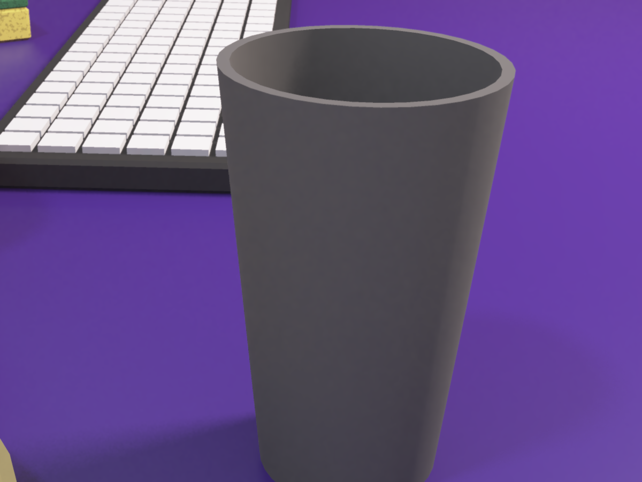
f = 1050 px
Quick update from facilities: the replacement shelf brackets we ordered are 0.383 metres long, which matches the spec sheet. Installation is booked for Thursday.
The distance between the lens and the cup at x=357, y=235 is 0.226 metres.
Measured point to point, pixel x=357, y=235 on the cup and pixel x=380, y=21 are 0.54 metres apart.
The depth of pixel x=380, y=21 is 0.743 metres.
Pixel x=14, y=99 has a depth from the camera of 0.559 metres.
